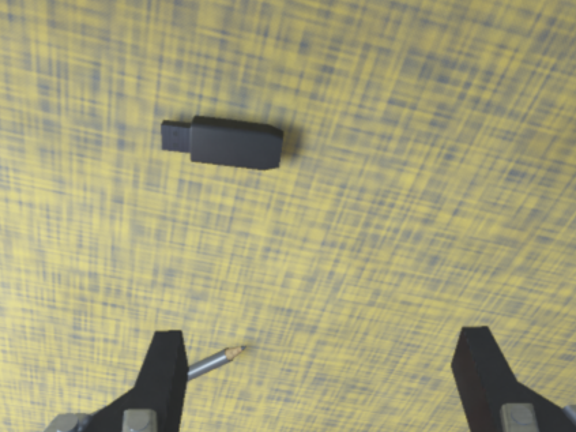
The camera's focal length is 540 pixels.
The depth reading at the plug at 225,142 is 0.22 m.
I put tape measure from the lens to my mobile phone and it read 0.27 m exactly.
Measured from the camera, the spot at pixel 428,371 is 0.32 m away.
